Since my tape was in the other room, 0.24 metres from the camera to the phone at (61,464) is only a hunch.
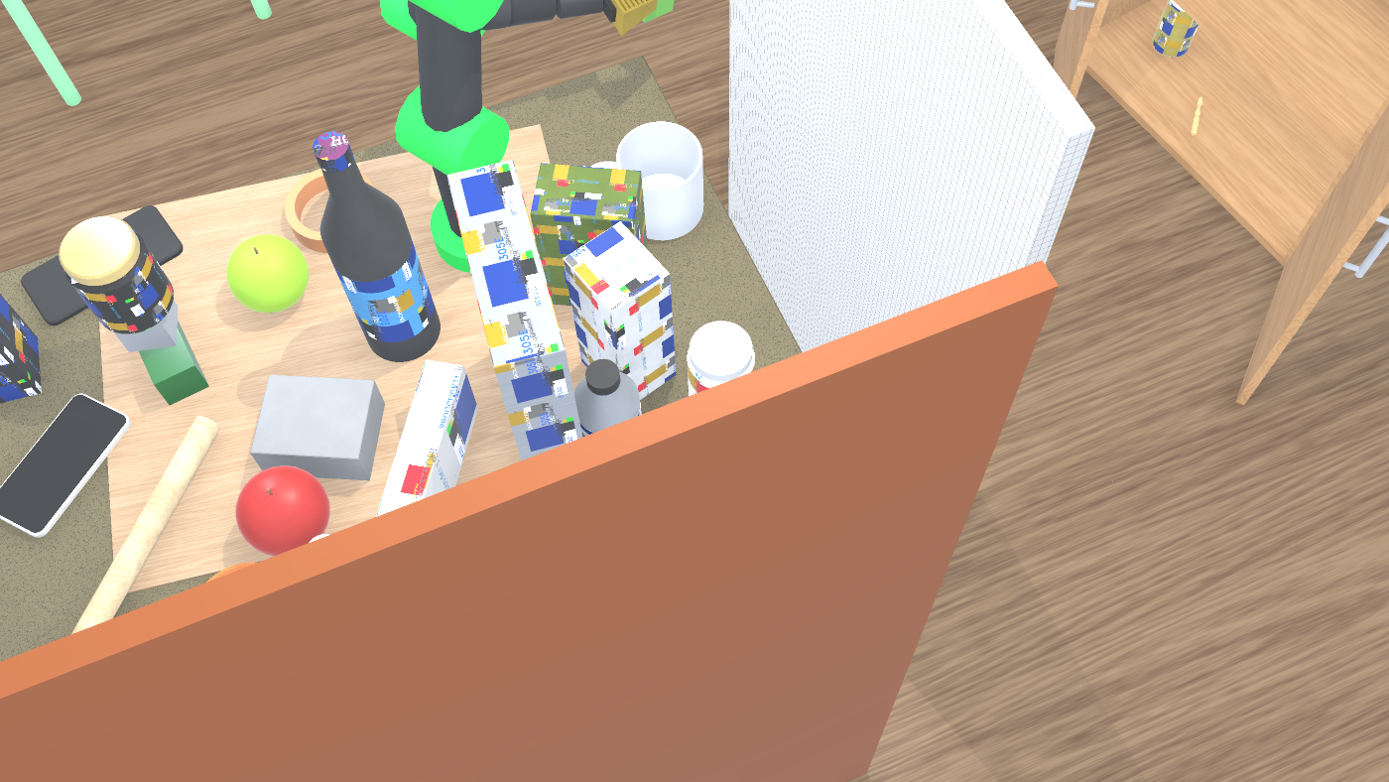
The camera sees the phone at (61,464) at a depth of 1.35 metres.
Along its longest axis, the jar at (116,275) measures 0.11 metres.
